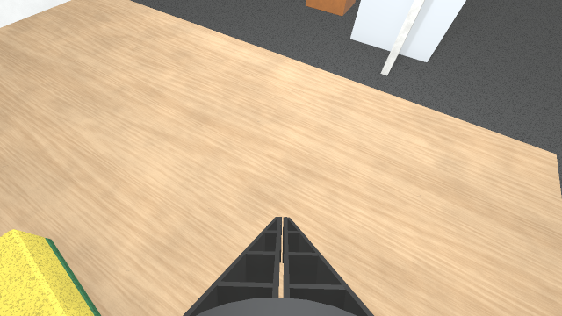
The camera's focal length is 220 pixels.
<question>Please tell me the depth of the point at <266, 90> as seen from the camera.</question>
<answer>11.9 inches</answer>
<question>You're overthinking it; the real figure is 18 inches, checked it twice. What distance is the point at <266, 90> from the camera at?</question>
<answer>18 inches</answer>
